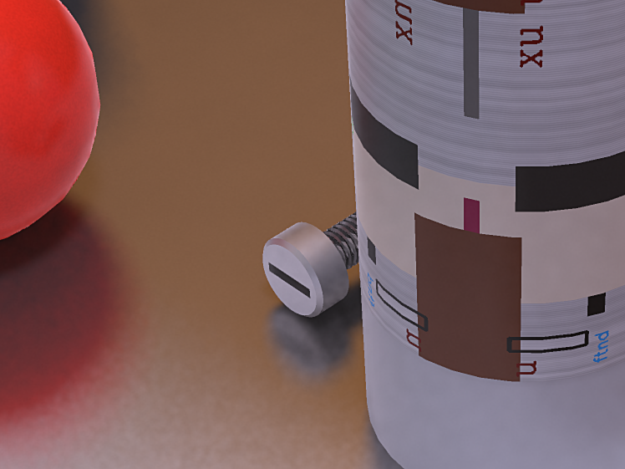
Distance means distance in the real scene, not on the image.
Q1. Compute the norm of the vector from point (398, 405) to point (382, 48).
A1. 0.098 meters

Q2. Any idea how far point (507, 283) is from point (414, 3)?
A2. 0.067 meters

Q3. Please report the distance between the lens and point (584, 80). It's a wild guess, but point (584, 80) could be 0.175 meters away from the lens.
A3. 0.385 meters

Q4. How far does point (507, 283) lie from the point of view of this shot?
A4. 0.417 meters

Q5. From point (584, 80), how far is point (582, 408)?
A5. 0.088 meters

